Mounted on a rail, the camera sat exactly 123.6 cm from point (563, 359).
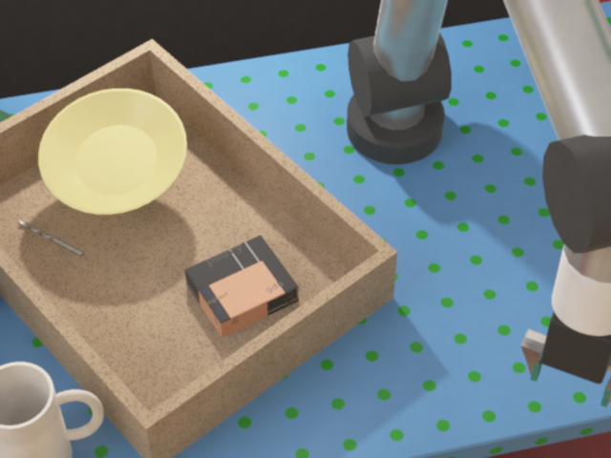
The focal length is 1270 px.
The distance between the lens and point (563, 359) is 123.6 cm.
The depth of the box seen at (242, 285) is 154.9 cm.
